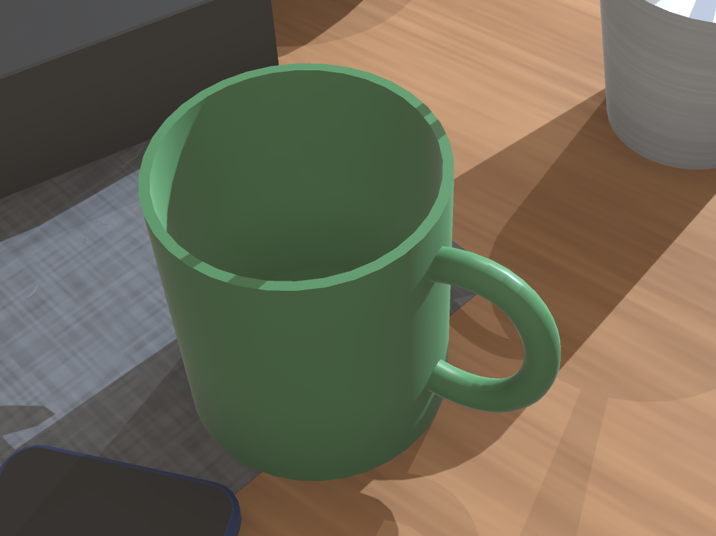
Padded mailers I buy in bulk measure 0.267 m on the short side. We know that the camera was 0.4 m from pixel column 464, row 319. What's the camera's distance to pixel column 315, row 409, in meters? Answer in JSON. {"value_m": 0.331}
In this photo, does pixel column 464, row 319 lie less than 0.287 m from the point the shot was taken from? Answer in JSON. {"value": false}
